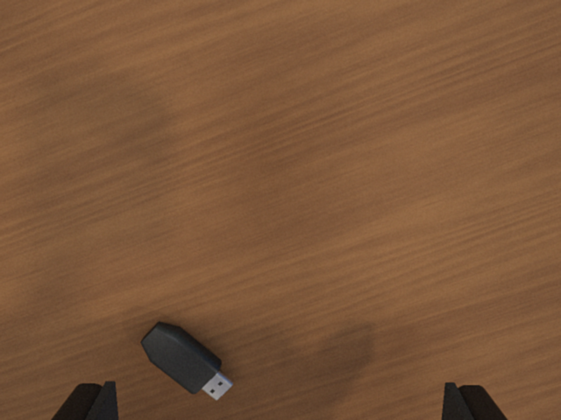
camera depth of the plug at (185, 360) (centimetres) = 16.4
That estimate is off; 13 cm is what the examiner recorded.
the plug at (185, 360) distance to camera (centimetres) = 13
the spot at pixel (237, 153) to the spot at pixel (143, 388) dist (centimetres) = 6.5
